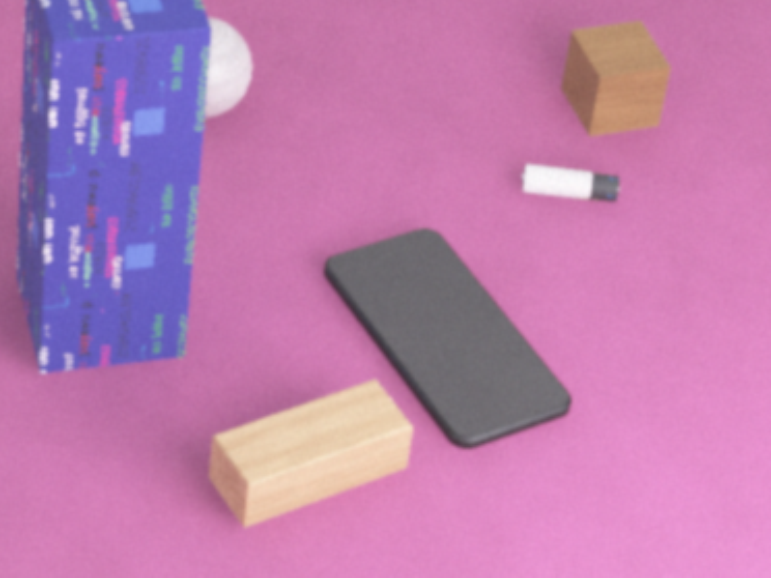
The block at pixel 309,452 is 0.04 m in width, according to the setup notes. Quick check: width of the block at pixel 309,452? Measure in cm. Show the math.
Physical size = 4.0 cm, as given
There's nothing to calculate: the width is 4.0 cm.
